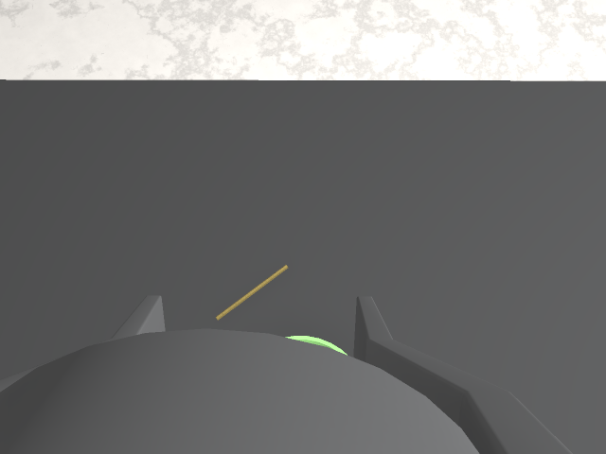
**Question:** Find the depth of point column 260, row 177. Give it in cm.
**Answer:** 44.9

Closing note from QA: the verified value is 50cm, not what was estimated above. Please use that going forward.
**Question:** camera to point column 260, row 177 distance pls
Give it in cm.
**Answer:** 50

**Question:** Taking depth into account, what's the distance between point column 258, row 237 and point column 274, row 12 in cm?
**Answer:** 151.1

